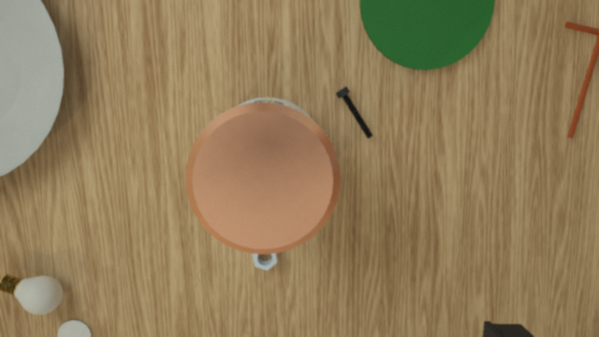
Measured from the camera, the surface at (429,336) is 14.3 in away.
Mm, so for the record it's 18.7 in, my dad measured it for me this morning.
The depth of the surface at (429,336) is 18.7 in.
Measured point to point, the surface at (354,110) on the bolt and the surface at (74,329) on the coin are 13.1 in apart.
